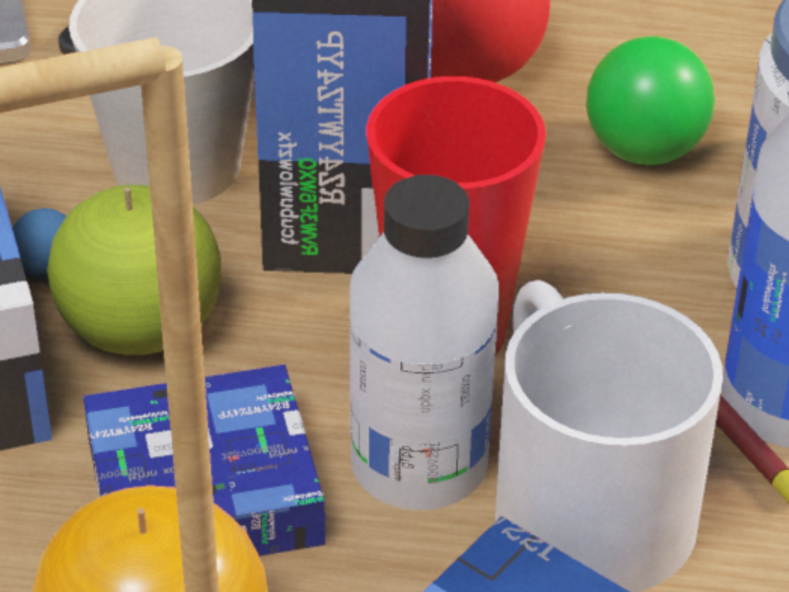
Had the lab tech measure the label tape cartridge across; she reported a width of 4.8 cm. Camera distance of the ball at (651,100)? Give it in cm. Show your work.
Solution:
Actual size ≈ 5.5 cm
Opposite edges: (586, 100), (714, 100)
Size in the image = 714 − 586 = 128 px
Focal length ≈ 2180 px
Distance = focal length × actual size / size in the image = 2180 × 5.5 / 128 = 93.7 cm
